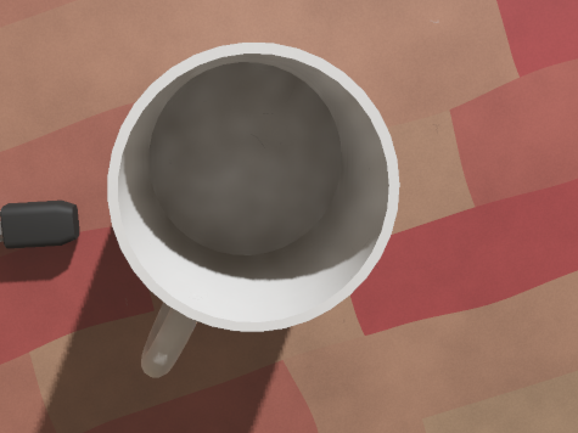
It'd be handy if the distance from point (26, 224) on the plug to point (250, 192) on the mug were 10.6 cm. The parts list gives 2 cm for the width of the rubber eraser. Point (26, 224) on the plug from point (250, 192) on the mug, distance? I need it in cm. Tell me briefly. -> Going straight from point (26, 224) on the plug to point (250, 192) on the mug covers 9.2 cm.
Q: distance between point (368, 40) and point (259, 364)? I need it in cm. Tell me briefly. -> The direct distance between point (368, 40) and point (259, 364) works out to 14.3 cm.
